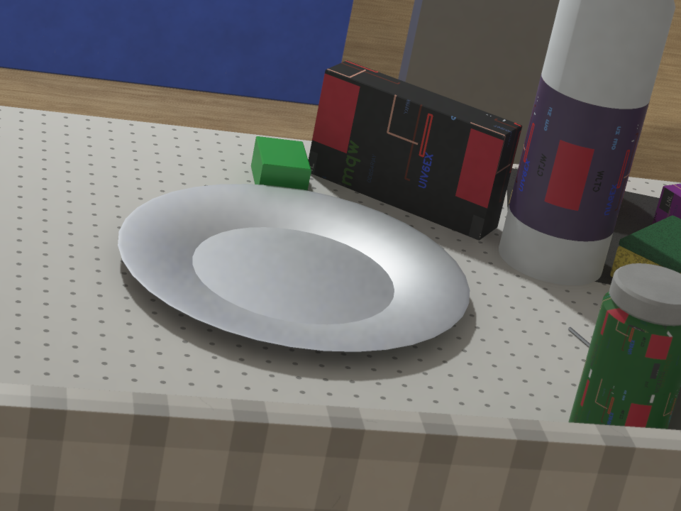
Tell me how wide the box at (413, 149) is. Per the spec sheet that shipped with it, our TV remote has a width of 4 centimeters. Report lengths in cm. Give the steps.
Distance ~ 145.3 cm
Edges: (390, 204), (432, 92)
Span in pixels = sqrt((432 - 390)**2 + (204 - 92)**2) = 120 px
Focal length ~ 1730 px
Actual span = distance * span in pixels / focal length = 145.3 * 120 / 1730 = 10.1 cm
